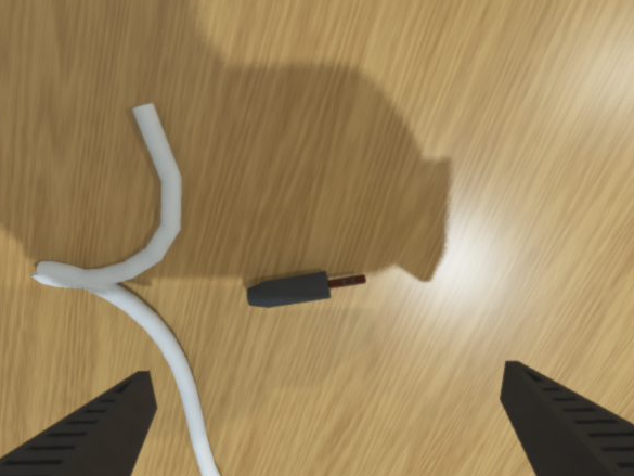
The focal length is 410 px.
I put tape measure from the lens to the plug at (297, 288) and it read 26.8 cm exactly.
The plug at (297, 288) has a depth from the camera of 26.8 cm.
